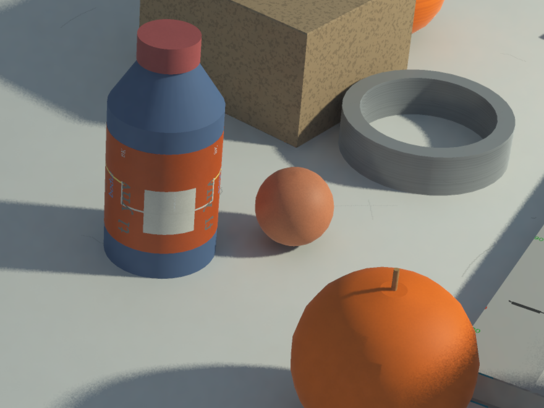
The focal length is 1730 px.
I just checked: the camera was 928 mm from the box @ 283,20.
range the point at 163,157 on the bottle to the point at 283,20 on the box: 155 mm
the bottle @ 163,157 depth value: 806 mm
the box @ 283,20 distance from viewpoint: 928 mm
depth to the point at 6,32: 1044 mm
